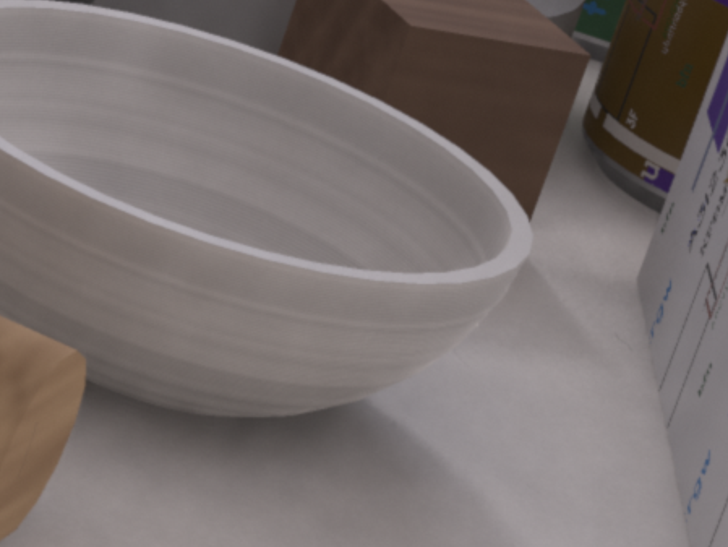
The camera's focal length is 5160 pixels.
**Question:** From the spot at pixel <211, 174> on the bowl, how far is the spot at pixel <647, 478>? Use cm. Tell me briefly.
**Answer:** Around 7.5 cm, point to point.

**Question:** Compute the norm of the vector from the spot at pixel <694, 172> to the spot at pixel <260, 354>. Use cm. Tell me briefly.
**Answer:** About 13.4 cm.

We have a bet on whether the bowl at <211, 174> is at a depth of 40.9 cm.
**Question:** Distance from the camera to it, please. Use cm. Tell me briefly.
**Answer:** Estimated at 72.7 cm.

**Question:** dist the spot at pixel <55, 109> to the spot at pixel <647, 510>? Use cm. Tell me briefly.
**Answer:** About 10 cm.

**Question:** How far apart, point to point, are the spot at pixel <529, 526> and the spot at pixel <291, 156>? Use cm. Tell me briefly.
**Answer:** About 7.3 cm apart.

